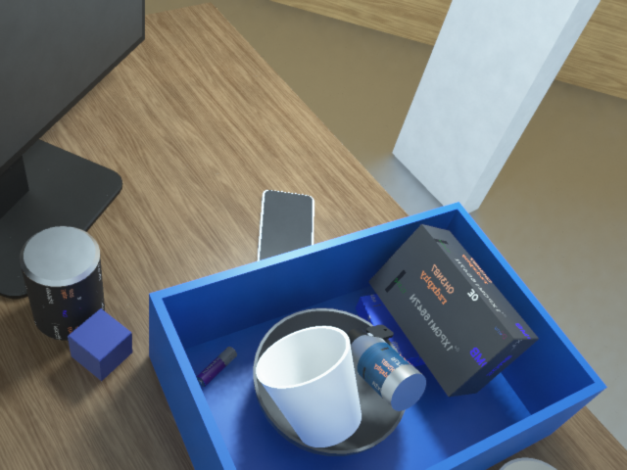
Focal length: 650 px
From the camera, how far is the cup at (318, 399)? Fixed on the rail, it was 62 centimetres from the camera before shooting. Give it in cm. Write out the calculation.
Distance ≈ 62.0 cm (given)
So the depth is 62.0 cm.
